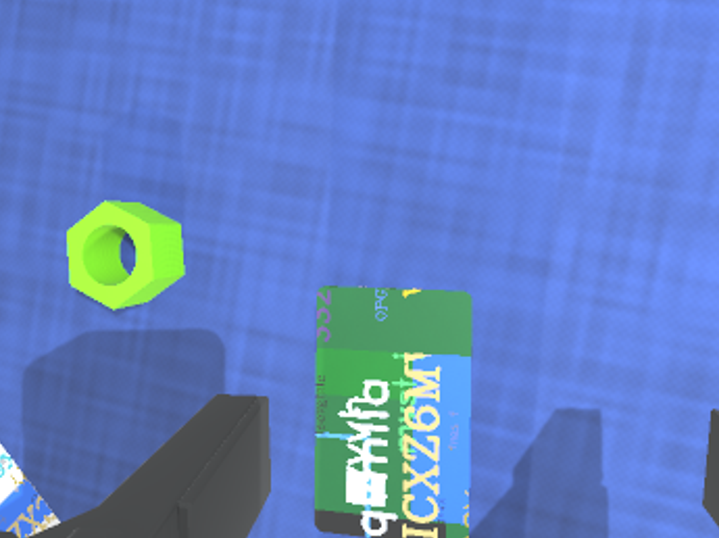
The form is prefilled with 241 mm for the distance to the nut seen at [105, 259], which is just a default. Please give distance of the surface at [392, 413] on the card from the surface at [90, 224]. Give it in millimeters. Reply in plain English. Going straight from the surface at [392, 413] on the card to the surface at [90, 224] covers 122 mm.
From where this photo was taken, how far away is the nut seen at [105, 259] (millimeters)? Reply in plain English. The range from the camera to the nut seen at [105, 259] is 201 mm.
